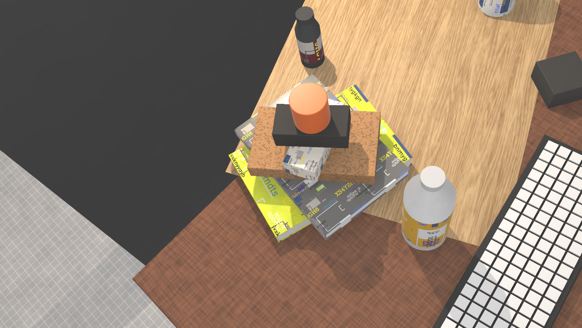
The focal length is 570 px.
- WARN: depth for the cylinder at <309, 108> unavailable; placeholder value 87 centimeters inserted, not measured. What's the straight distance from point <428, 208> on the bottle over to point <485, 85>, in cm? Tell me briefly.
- Between point <428, 208> on the bottle and point <485, 85>, the distance is 33.6 centimeters.
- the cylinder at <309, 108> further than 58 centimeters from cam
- Yes
